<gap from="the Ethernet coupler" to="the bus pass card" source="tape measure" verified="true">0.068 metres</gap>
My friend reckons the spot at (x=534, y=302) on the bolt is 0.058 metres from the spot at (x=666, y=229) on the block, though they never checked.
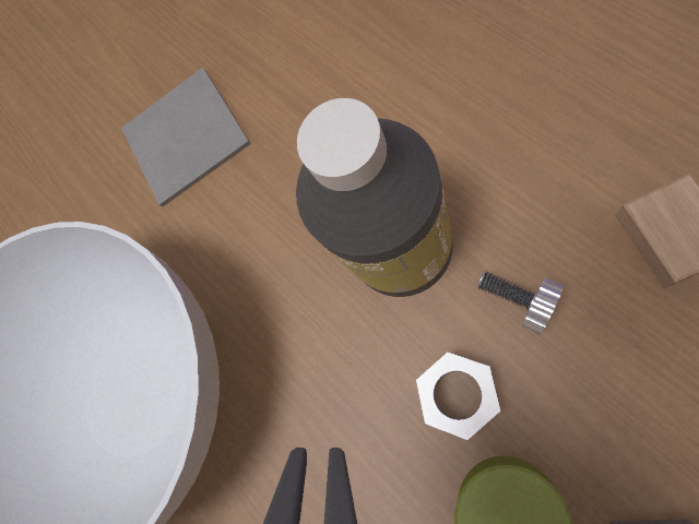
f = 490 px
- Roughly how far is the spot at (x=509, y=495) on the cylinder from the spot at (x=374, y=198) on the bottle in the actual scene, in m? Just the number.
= 0.15
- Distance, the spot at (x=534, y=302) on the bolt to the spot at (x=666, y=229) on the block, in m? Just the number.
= 0.077
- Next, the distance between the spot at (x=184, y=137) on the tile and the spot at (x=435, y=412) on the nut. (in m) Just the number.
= 0.259
